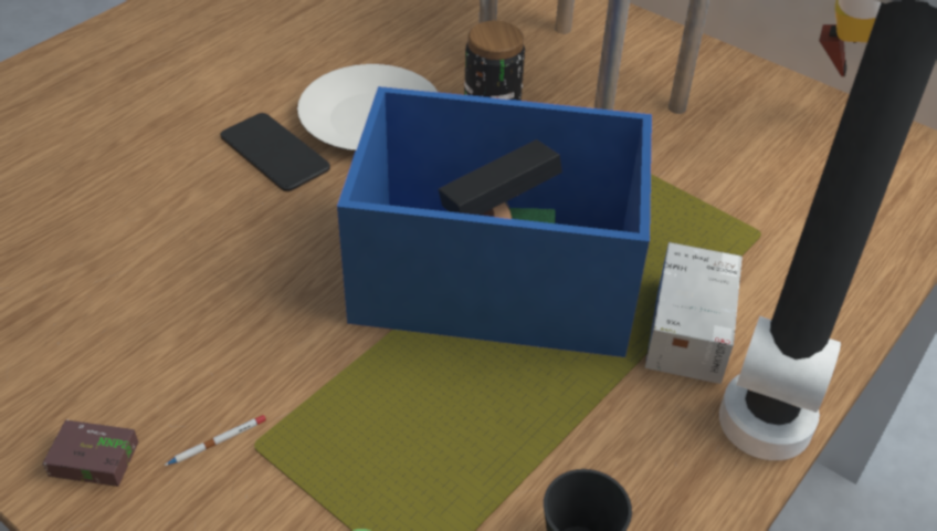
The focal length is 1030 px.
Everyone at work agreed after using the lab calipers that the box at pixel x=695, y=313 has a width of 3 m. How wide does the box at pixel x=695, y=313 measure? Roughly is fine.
3 m can't be right. It looks like about 3in.
